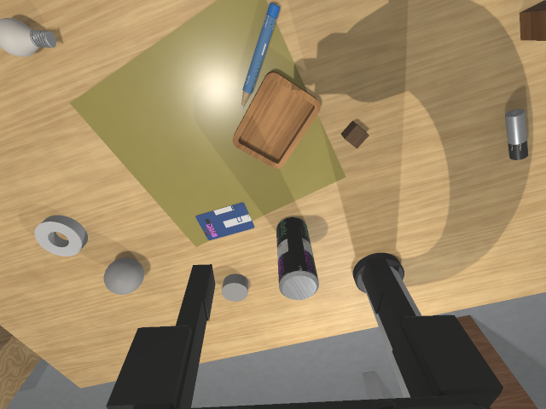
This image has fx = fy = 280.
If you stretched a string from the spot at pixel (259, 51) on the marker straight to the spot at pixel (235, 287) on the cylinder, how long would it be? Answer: 387mm
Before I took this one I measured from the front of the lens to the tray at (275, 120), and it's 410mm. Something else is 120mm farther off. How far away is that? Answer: 530mm
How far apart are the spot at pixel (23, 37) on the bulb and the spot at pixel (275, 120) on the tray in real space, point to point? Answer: 313mm
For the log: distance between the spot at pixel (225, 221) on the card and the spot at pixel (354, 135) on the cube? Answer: 256mm
